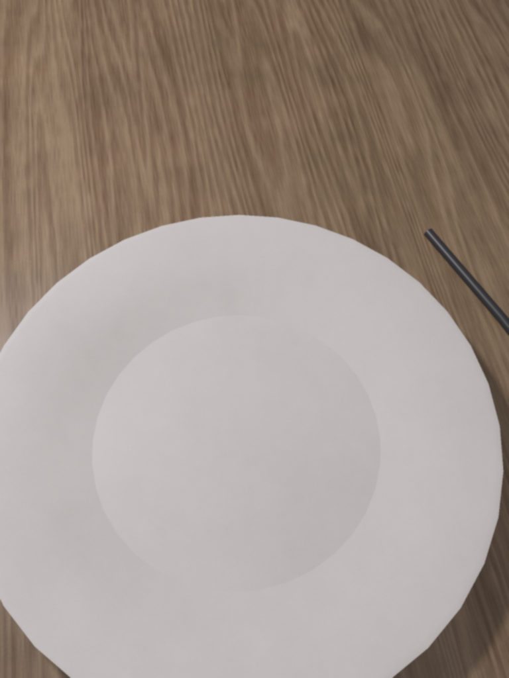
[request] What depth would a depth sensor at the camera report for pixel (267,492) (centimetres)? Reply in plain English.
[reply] Pixel (267,492) sits about 31.7 centimetres away.
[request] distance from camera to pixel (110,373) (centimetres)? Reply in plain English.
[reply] About 34.5 centimetres.
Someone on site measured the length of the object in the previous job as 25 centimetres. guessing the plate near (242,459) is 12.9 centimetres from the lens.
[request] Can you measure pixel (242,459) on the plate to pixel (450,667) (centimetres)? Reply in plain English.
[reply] 12.5 centimetres or so.
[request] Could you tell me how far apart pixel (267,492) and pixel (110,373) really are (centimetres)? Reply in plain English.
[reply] That's roughly 10 centimetres.
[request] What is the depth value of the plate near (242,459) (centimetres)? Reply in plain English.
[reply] Close to 32.5 centimetres.
